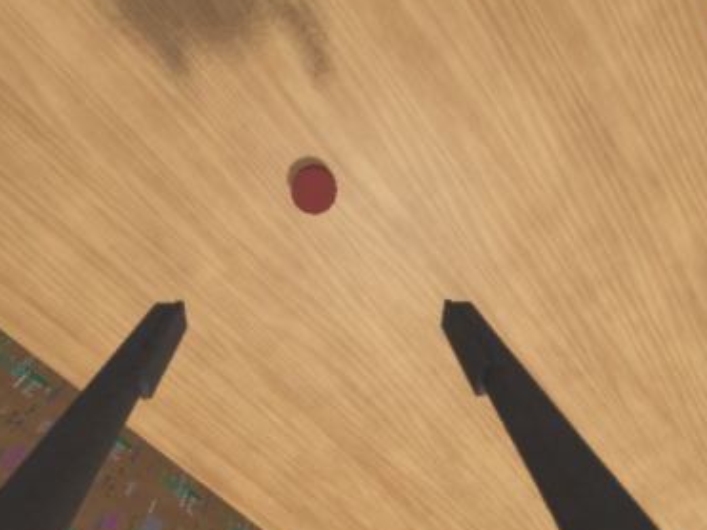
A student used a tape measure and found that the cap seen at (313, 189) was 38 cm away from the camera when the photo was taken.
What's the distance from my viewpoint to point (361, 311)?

45.7 cm

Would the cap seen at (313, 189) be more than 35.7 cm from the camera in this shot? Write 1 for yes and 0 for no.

1

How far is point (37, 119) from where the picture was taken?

36.8 cm

